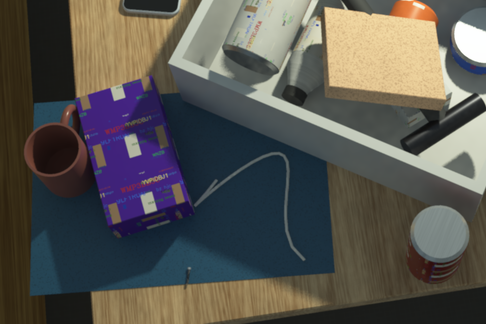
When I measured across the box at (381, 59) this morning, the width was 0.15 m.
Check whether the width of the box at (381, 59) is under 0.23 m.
Yes.
